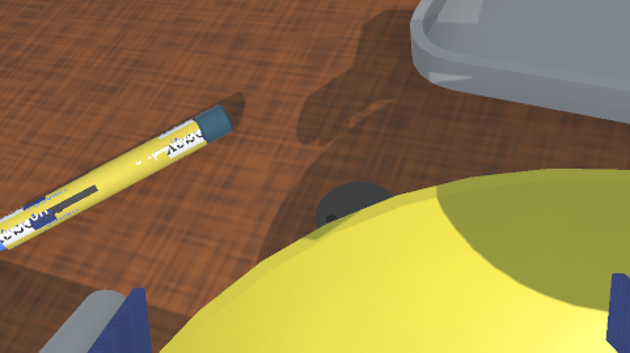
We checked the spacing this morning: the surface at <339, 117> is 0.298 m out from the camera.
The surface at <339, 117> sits 0.298 m from the camera.
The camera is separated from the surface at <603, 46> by 0.29 m.
